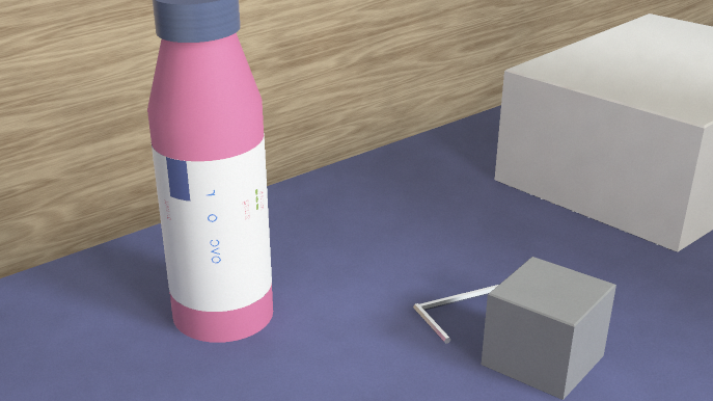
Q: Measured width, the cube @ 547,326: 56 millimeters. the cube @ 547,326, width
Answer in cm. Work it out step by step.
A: Physical size ≈ 5.6 cm, as given
No estimate is needed, so the answer is 5.6 cm.
